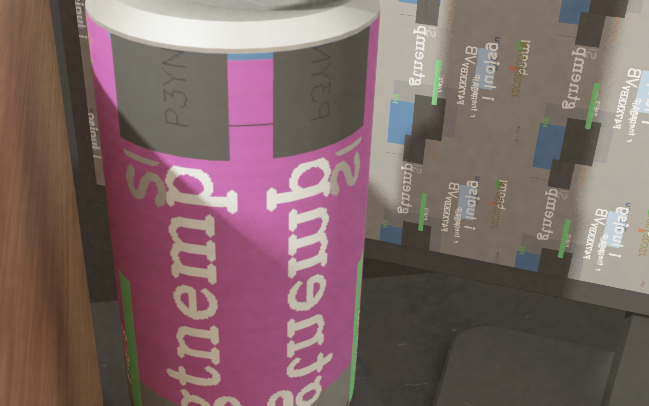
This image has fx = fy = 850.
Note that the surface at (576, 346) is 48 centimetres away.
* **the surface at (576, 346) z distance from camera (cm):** 48
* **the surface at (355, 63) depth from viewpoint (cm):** 18
